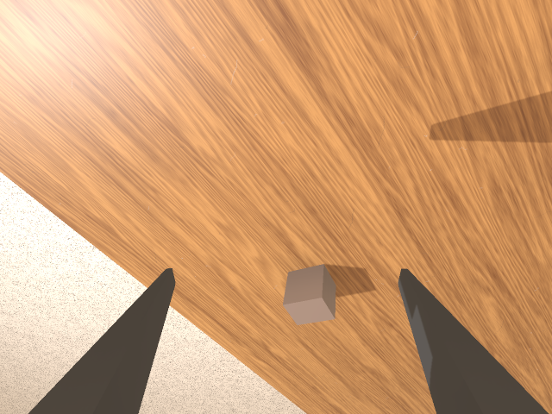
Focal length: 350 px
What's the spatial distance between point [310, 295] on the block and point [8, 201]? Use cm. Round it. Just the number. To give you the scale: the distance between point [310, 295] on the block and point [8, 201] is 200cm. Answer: 200
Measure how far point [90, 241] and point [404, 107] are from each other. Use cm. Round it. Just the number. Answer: 43
